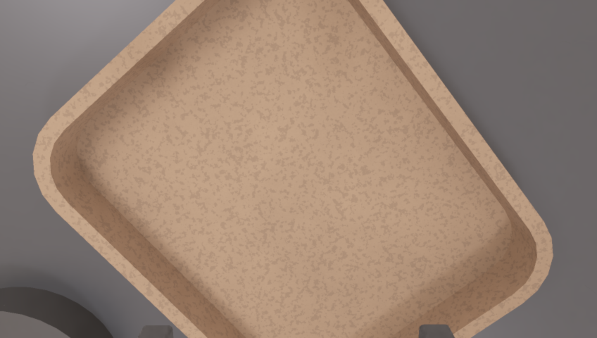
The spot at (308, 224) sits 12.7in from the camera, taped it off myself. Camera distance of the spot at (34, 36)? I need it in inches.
The range from the camera to the spot at (34, 36) is 11.4in.

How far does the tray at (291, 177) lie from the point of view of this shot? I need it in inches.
The depth at the tray at (291, 177) is 12.3in.

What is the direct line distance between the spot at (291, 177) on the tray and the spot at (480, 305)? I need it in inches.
The segment joining the spot at (291, 177) on the tray and the spot at (480, 305) has a length of 6.2in.

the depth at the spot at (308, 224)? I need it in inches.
The depth of the spot at (308, 224) is 12.7in.

